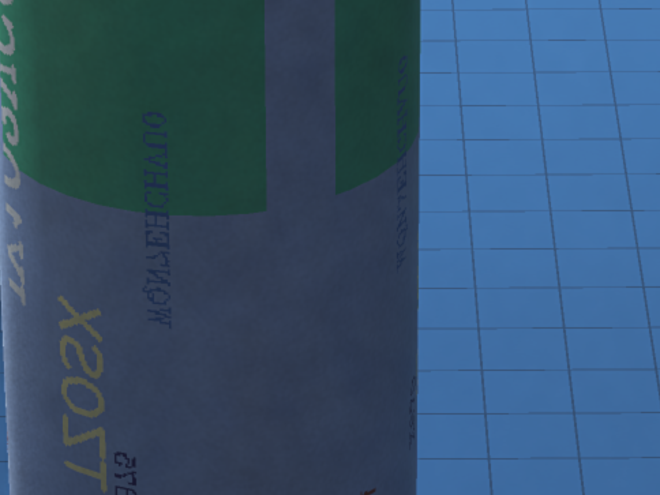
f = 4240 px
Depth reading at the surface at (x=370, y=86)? 20 in
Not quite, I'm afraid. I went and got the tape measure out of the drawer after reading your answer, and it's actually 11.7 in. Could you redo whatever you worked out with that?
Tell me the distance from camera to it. 11.7 in
